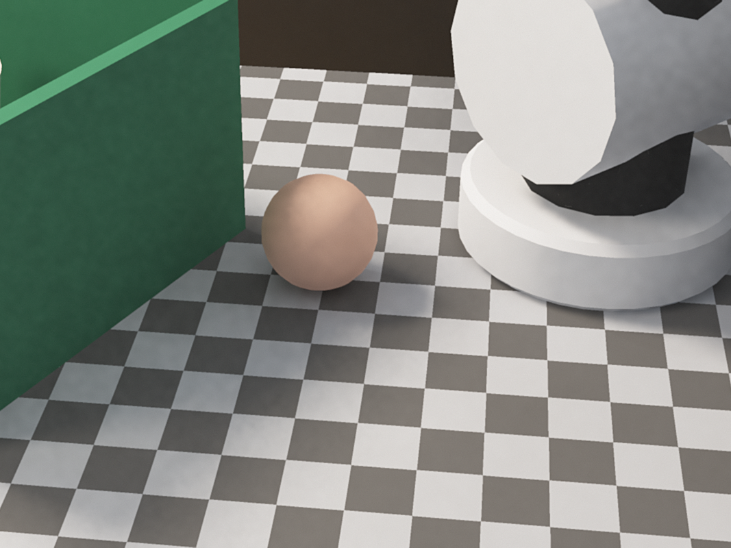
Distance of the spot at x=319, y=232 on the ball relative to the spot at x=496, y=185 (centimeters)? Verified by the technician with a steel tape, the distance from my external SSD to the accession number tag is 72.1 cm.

9.5 cm.

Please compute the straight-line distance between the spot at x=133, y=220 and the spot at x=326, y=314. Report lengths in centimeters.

9.4 cm.

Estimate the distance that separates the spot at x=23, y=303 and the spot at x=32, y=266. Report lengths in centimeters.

1.5 cm.

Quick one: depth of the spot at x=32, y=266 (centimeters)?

55.9 cm.

